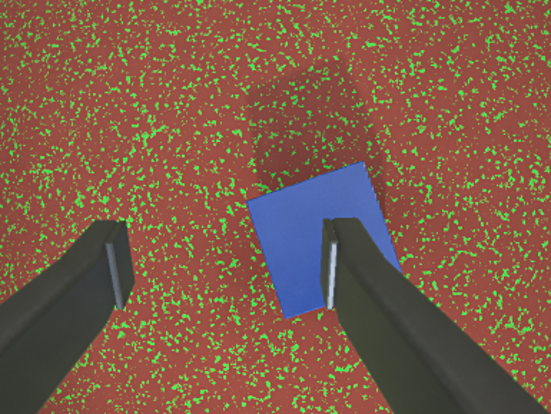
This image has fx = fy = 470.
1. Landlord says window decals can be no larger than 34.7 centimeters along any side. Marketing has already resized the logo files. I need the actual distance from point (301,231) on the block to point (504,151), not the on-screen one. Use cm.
Between point (301,231) on the block and point (504,151), the distance is 13.8 centimetres.
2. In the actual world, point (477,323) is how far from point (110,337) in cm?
Point (477,323) and point (110,337) are 21.6 centimetres apart.
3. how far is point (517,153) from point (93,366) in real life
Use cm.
A straight line from point (93,366) to point (517,153) would be 28.7 centimetres long.
